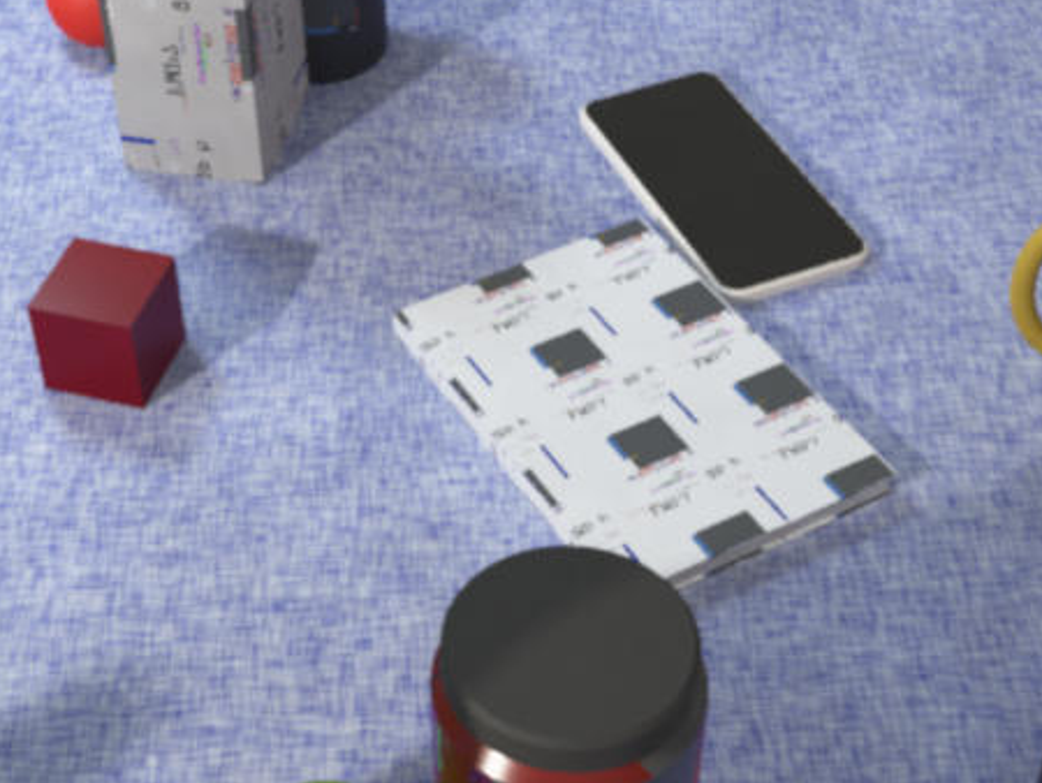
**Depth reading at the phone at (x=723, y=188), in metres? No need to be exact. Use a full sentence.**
The phone at (x=723, y=188) sits 0.95 m from the camera.

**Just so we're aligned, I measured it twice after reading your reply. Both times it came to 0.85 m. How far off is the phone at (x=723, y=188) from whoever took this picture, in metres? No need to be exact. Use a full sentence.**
The distance from the camera to the phone at (x=723, y=188) is 0.85 m.

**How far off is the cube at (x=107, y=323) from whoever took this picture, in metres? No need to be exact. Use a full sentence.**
Seen from the camera, the cube at (x=107, y=323) lies at a depth of 0.76 m.

